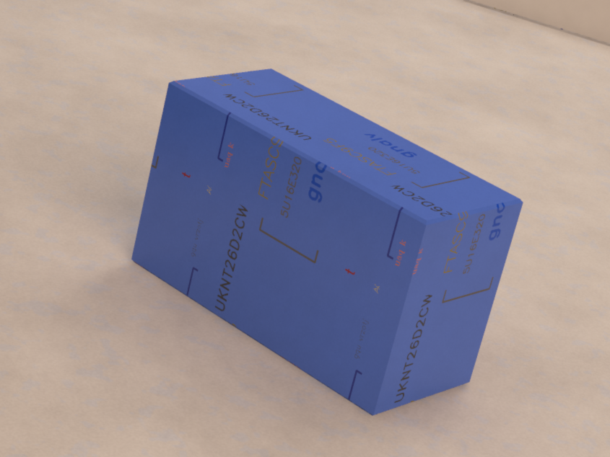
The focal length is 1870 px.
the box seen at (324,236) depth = 47.4 centimetres
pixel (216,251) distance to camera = 50.1 centimetres
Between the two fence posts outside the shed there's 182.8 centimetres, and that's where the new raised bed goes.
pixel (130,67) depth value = 67.4 centimetres
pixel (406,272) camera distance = 45.8 centimetres
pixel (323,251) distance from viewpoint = 47.5 centimetres
